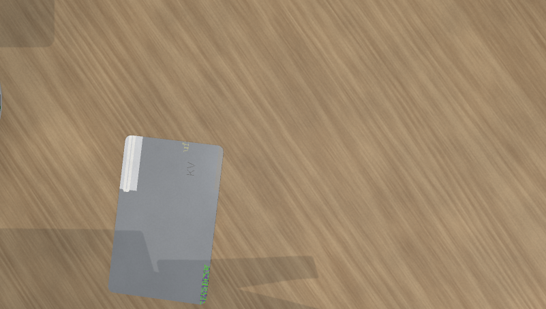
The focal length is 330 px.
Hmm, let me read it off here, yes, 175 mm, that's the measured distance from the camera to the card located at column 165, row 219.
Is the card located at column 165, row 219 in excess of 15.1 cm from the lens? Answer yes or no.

Yes

